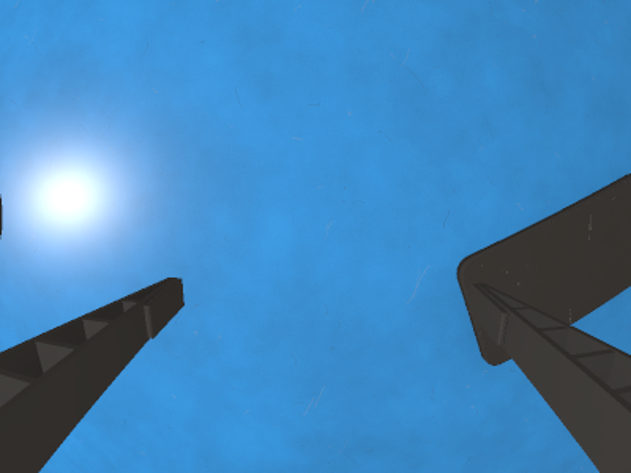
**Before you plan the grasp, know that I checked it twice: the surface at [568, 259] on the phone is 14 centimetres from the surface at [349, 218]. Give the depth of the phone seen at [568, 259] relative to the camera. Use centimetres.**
about 21 centimetres

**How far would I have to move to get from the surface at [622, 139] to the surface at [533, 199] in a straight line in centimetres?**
about 8.9 centimetres

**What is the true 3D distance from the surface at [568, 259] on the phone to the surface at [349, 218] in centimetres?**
14 centimetres

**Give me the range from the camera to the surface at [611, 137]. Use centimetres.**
about 20.7 centimetres

